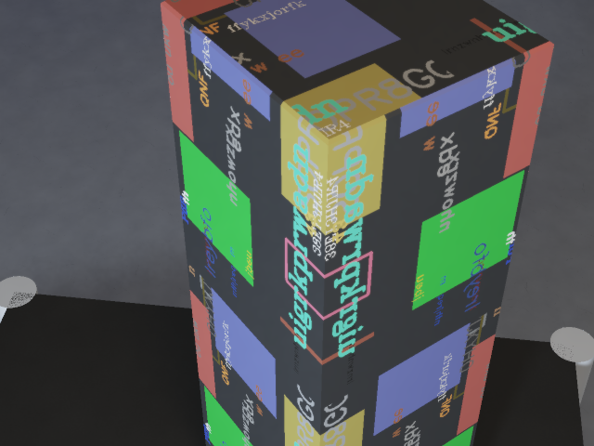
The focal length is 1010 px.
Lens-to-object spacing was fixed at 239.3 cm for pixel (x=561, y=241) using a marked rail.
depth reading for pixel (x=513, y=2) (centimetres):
319.9
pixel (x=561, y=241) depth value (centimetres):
239.3
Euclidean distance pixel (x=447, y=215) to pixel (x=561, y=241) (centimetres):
217.9
